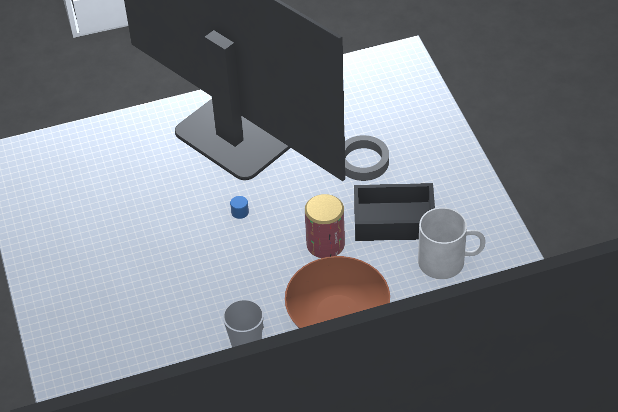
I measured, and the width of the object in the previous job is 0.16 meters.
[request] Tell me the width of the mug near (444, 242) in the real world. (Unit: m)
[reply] Just about 0.13 meters.
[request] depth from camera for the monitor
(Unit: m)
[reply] Roughly 2.77 meters from the viewpoint.
